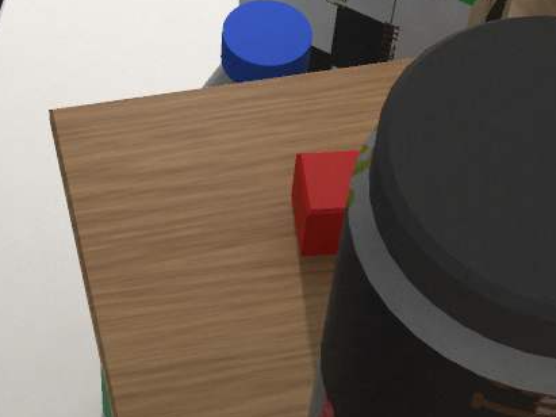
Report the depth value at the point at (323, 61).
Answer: around 596 millimeters
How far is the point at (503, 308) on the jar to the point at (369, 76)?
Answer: around 228 millimeters
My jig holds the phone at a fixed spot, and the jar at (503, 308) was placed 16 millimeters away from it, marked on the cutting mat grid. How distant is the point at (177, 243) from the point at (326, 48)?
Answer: around 182 millimeters
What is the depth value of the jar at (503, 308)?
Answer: That 16 millimeters doesn't fit this picture. I'd estimate 254 millimeters.
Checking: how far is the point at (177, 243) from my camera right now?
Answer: around 430 millimeters
